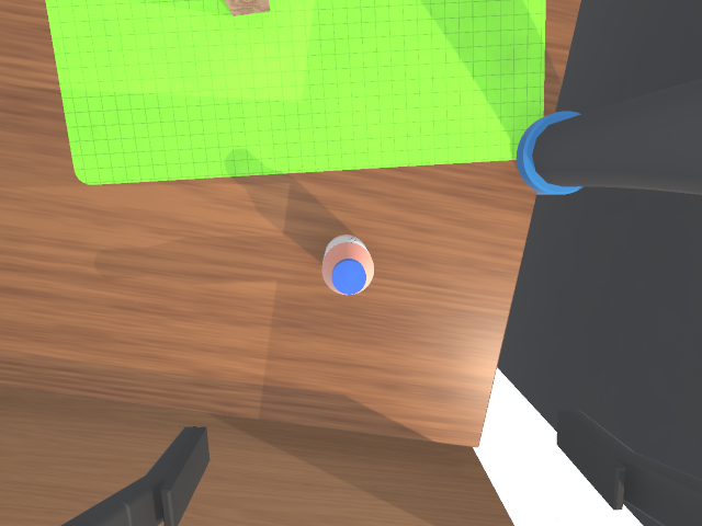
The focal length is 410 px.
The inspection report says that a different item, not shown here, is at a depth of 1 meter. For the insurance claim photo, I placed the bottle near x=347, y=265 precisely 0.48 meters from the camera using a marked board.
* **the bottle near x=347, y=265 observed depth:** 0.48 meters.
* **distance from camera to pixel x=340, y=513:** 0.57 meters.
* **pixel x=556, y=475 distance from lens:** 1.75 meters.
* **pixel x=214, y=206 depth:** 0.63 meters.
